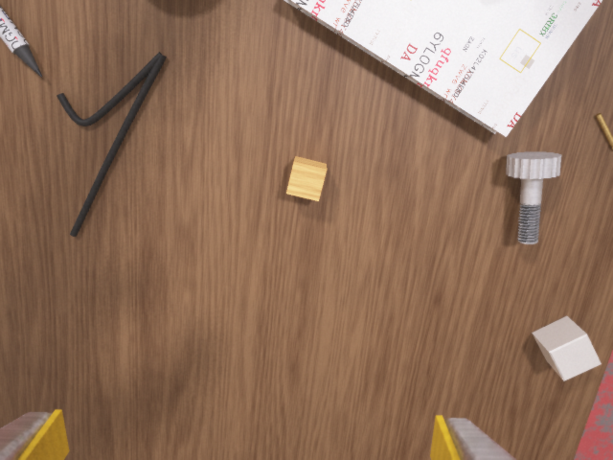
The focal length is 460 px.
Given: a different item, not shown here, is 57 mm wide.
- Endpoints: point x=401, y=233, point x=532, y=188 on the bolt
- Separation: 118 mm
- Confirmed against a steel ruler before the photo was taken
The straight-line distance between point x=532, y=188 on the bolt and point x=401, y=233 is 118 mm.
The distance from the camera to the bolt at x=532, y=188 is 390 mm.
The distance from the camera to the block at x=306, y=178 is 391 mm.
